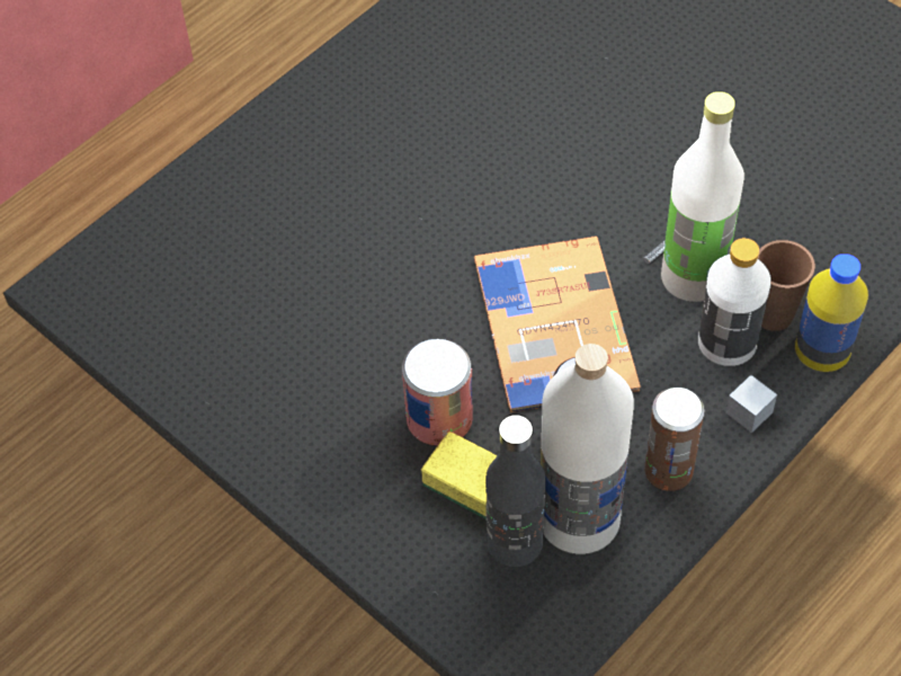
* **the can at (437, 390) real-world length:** 0.4 ft
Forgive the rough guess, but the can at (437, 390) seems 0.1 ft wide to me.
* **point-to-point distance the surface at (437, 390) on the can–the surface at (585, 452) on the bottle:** 0.7 ft
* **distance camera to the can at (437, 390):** 5.9 ft
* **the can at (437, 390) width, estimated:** 0.2 ft
